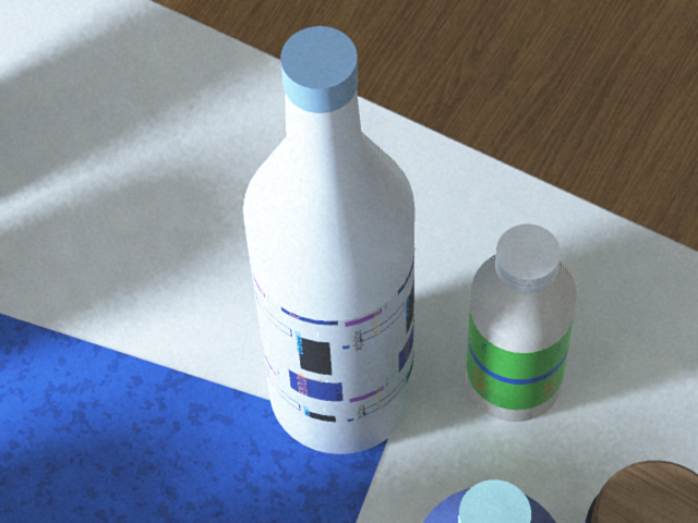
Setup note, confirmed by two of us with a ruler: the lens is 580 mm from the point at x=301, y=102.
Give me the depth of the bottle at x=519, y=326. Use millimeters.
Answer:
about 702 mm
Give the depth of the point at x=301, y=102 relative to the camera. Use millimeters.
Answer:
580 mm
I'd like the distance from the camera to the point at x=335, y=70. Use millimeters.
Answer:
about 574 mm
